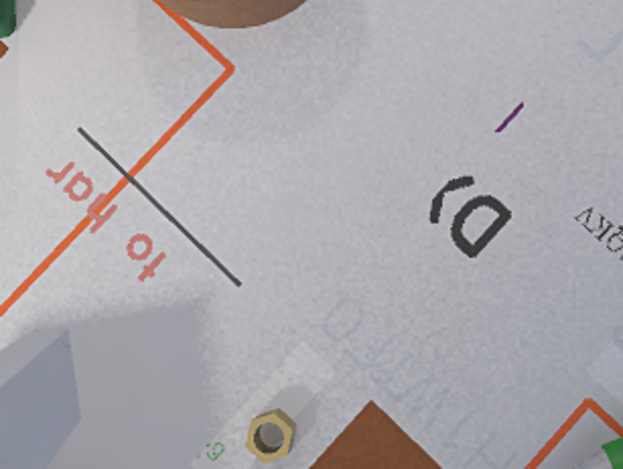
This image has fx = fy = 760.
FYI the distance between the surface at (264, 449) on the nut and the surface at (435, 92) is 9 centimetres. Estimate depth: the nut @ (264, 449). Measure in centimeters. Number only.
18.1

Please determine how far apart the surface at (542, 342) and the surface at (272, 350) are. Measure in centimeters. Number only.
6.2

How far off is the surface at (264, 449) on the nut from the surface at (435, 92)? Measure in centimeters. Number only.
9

